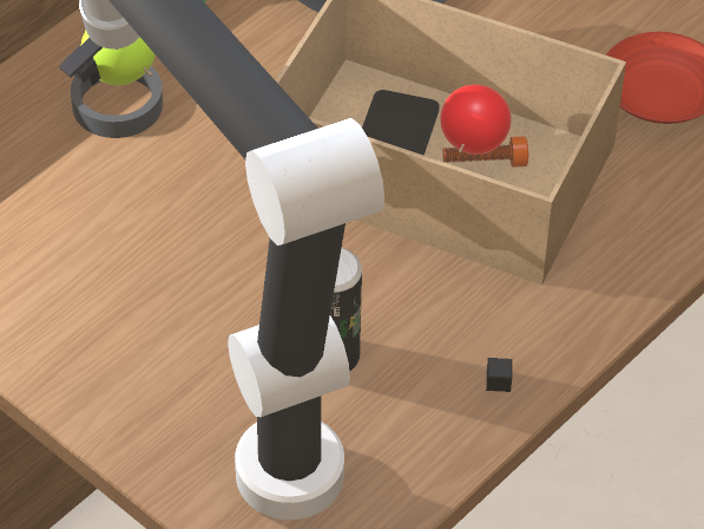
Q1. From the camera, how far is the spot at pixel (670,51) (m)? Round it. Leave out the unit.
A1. 2.5

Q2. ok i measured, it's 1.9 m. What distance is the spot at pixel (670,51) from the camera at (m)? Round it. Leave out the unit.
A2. 1.9

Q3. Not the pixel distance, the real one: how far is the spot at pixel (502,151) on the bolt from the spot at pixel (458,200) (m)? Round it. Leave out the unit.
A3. 0.1

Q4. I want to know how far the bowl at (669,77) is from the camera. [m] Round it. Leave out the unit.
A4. 1.9

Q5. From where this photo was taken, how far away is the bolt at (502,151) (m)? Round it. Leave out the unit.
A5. 1.8

